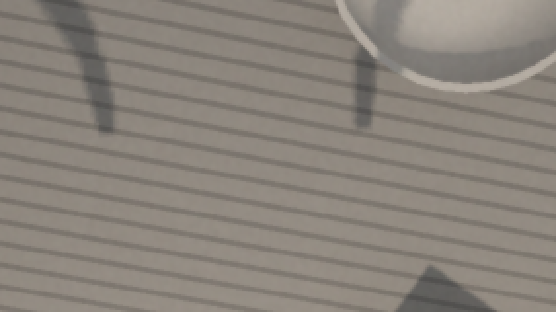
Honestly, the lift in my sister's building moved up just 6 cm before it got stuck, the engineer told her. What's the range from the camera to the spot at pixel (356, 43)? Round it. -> Roughly 22 cm.
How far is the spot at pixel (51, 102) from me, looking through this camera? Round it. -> That's 21 cm.
